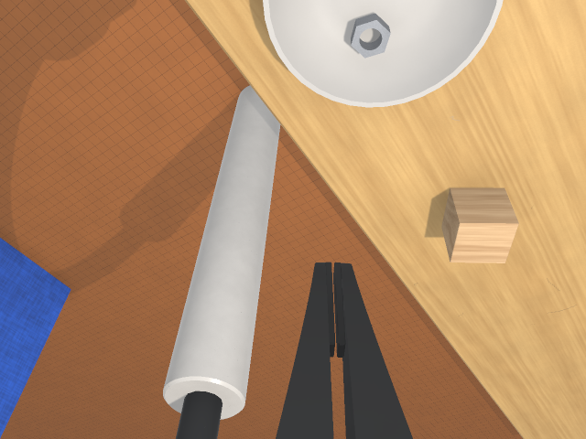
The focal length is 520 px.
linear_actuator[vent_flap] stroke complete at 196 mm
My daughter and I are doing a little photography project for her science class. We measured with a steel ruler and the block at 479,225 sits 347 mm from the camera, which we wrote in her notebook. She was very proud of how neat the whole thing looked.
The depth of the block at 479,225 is 347 mm.
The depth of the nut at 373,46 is 296 mm.
